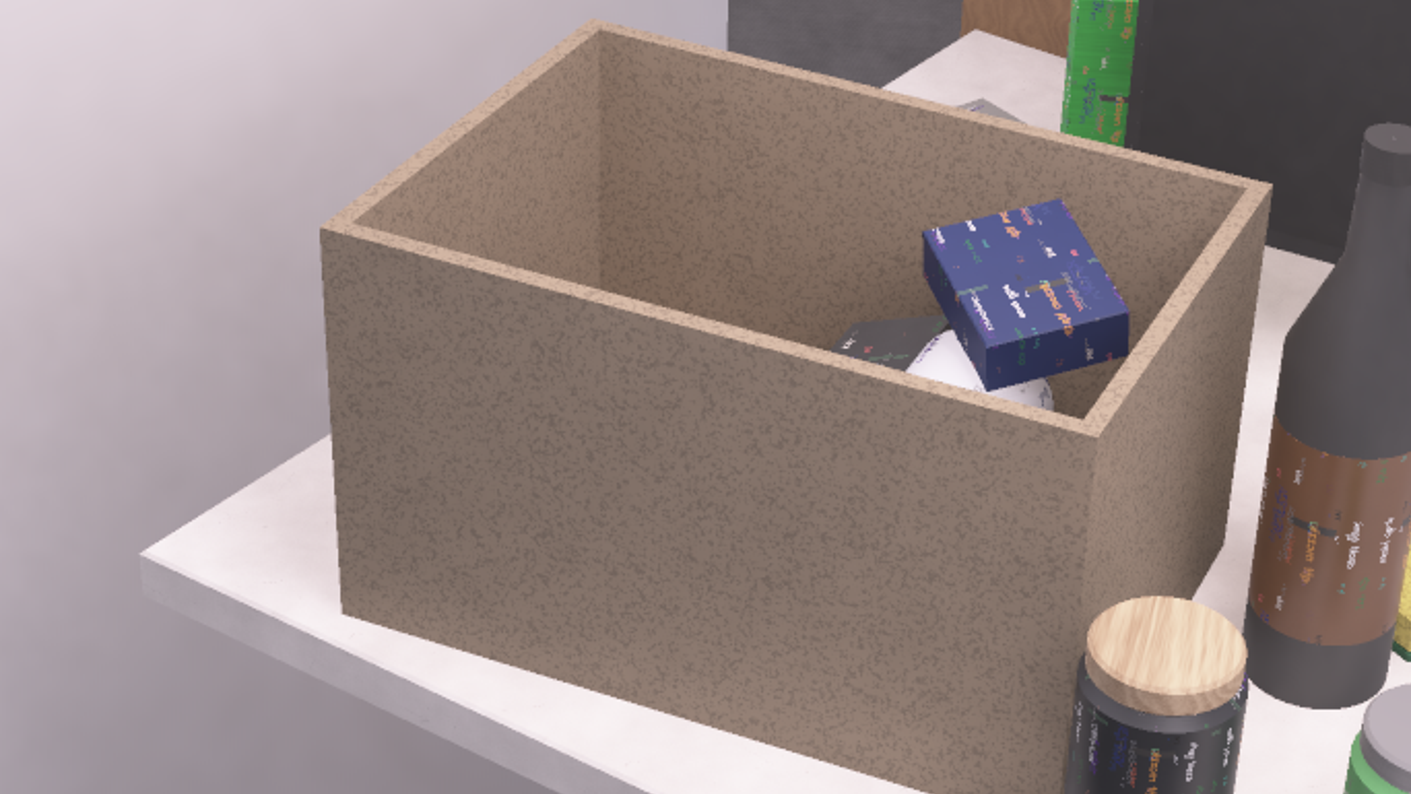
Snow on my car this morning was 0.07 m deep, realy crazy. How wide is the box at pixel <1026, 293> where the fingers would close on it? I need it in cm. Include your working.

Distance from the camera ~ 140.7 cm
Edges: (945, 314), (1105, 274)
Span in pixels = sqrt((1105 - 945)**2 + (314 - 274)**2) = 165 px
Focal length ~ 2910 px
Physical span = distance from the camera * span in pixels / focal length = 140.7 * 165 / 2910 = 8.0 cm
